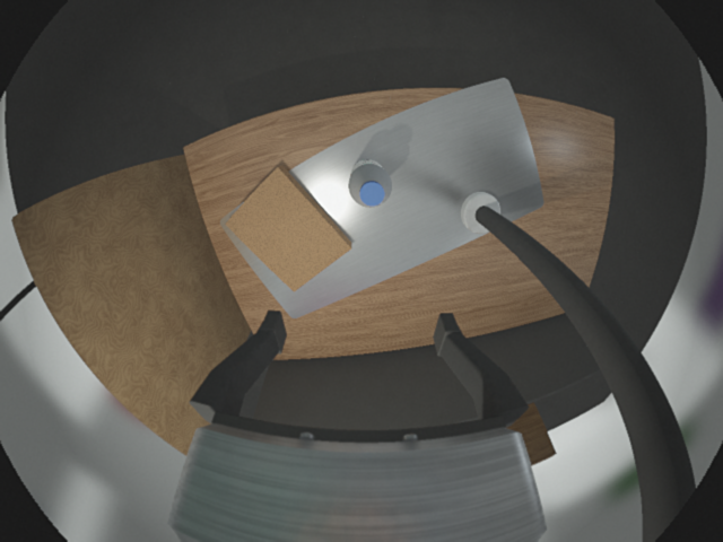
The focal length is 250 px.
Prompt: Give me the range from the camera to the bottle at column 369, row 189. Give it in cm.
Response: 28.7 cm.

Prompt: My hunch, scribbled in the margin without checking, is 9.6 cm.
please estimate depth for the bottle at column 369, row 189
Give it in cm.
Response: 28.7 cm.

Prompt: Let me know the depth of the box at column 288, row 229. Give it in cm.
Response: 47 cm.

